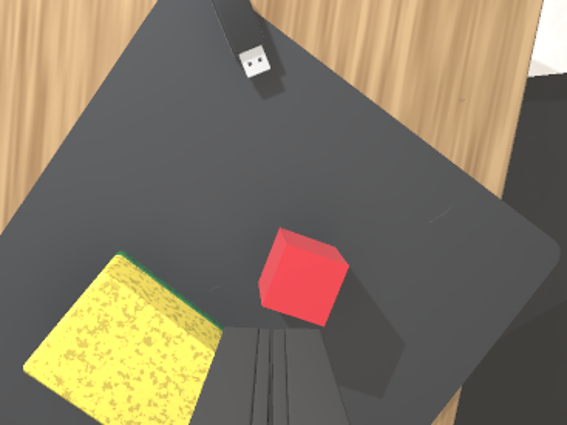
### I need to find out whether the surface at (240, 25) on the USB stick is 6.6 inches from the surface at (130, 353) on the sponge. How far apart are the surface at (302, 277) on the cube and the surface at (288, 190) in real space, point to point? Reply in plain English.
The vector from the surface at (302, 277) on the cube to the surface at (288, 190) has a length of 1.9 inches.

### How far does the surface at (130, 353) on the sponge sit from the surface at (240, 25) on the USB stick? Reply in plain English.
Measured point to point, the surface at (240, 25) on the USB stick and the surface at (130, 353) on the sponge are 6.3 inches apart.

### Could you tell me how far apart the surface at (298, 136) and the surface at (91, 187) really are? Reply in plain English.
The distance from the surface at (298, 136) to the surface at (91, 187) is 4.2 inches.

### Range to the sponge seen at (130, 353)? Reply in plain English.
The range from the camera to the sponge seen at (130, 353) is 8.9 inches.

